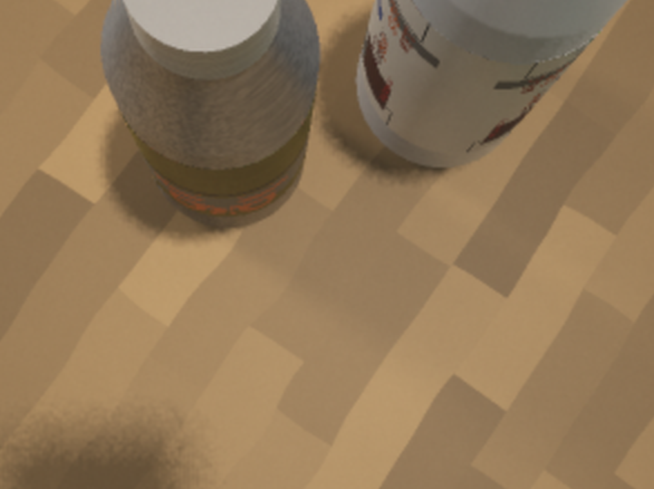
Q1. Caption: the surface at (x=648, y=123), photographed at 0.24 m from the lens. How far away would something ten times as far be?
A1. 2.4 m

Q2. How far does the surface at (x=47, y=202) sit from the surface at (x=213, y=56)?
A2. 0.103 m

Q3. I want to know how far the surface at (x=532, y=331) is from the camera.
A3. 0.226 m

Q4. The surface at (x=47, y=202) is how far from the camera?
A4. 0.223 m

